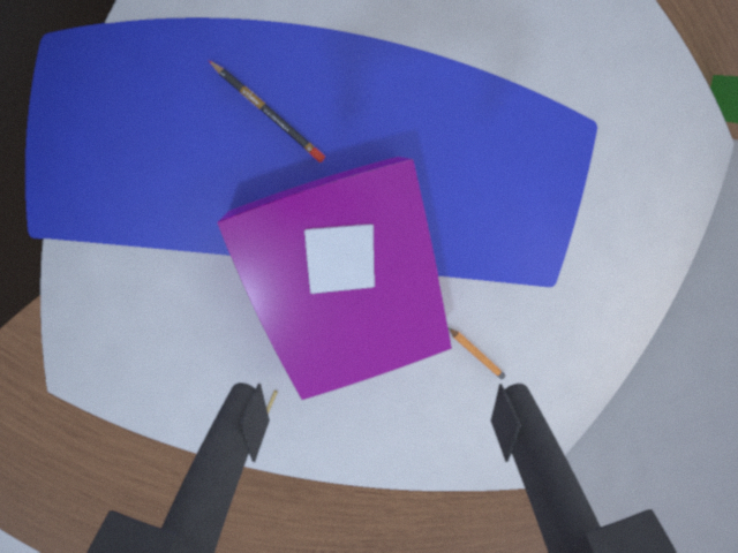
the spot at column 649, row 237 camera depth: 0.418 m
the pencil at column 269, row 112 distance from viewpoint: 0.268 m
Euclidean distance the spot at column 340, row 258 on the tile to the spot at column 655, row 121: 0.494 m
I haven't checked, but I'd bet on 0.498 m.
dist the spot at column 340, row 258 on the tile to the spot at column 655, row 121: 0.494 m
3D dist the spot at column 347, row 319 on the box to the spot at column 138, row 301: 0.229 m
